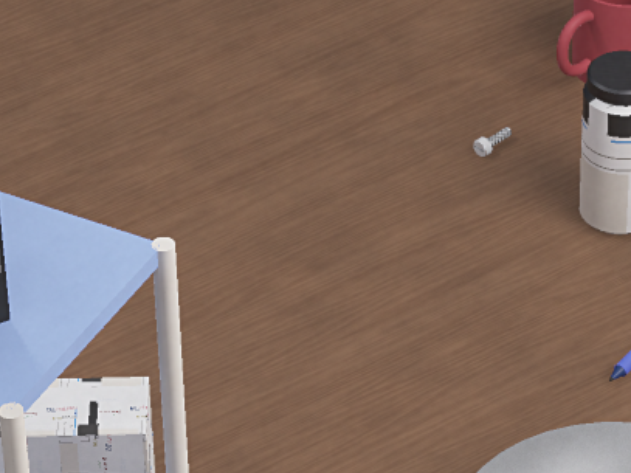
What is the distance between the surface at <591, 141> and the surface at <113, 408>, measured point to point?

Approximately 1.9 ft

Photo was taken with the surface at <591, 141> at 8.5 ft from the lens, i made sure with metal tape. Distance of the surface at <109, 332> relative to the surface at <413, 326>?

Approximately 0.7 ft

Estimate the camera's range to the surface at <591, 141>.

8.5 ft

